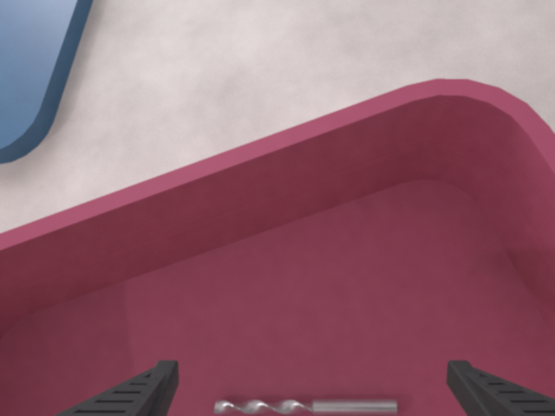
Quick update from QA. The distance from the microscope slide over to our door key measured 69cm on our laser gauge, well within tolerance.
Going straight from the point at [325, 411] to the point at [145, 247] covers 11.1cm.
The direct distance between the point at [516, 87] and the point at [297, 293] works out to 16.6cm.
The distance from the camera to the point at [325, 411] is 19.4cm.
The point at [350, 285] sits 21.9cm from the camera.
